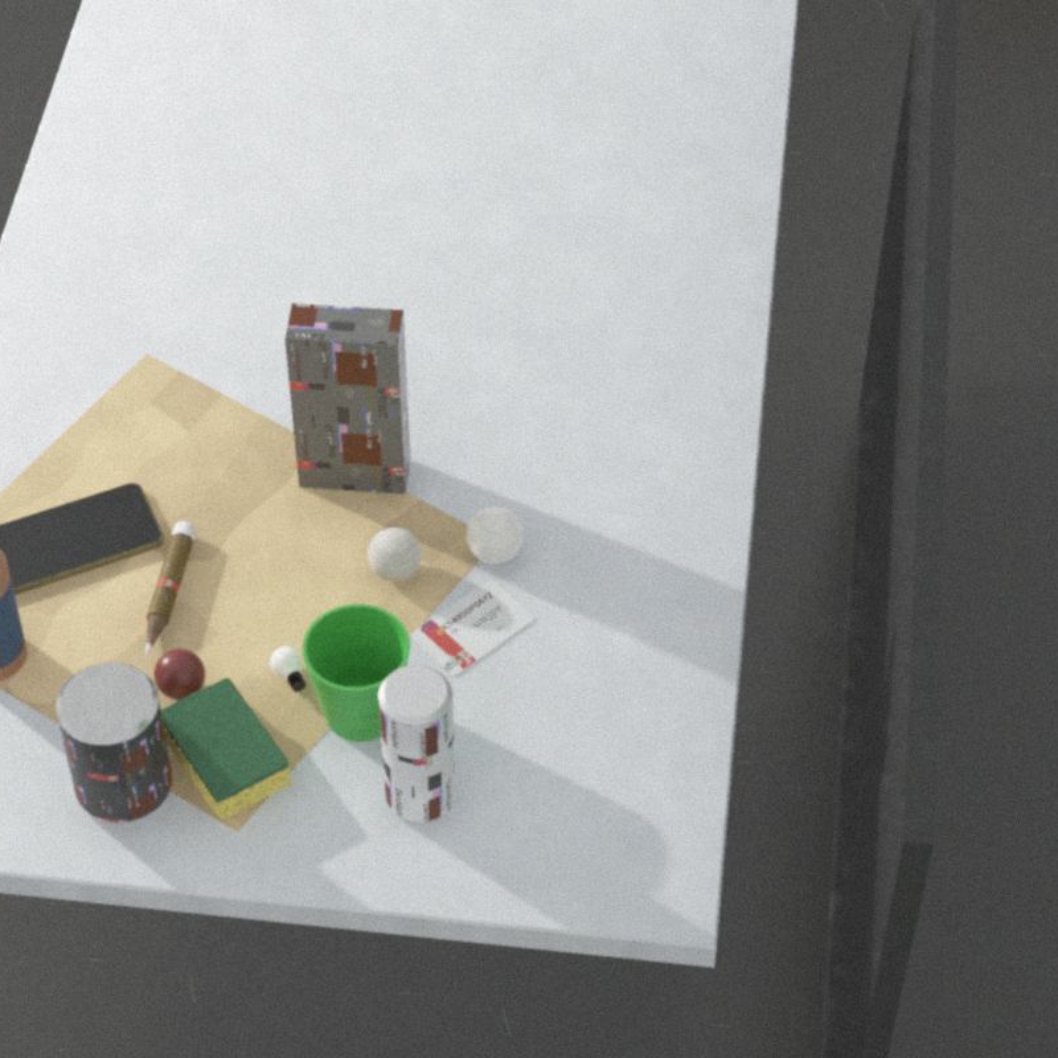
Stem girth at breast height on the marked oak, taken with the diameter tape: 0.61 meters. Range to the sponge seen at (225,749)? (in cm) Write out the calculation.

True size: about 6.6 cm
Edge pixels: (188, 772), (260, 723)
Size in pixels = sqrt((260 - 188)^2 + (772 - 723)^2) = 87 px
Focal length: about 2730 px
Distance from the camera = focal length * true size / size in pixels = 2730 * 6.6 / 87 = 207.1 cm
